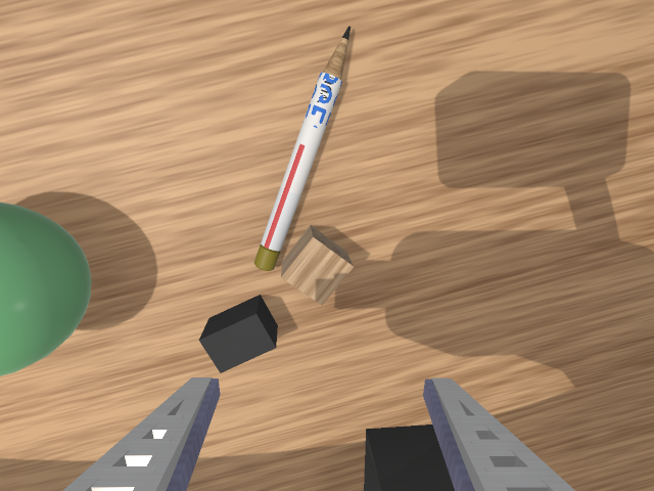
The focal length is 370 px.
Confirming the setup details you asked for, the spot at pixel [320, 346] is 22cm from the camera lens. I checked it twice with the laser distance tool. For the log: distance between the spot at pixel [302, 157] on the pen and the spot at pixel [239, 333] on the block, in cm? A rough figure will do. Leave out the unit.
9
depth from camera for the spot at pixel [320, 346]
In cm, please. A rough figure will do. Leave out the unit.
22
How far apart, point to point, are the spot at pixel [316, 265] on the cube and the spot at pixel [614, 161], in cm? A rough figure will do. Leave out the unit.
17
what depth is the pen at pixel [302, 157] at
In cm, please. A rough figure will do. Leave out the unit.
18
